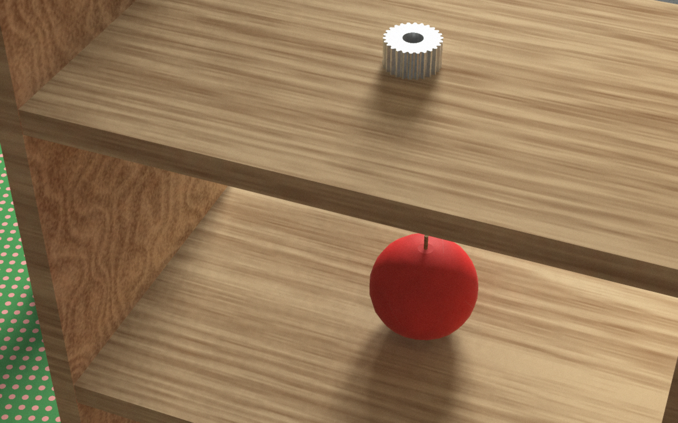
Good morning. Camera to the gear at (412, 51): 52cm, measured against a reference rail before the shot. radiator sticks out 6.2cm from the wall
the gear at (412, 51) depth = 52cm
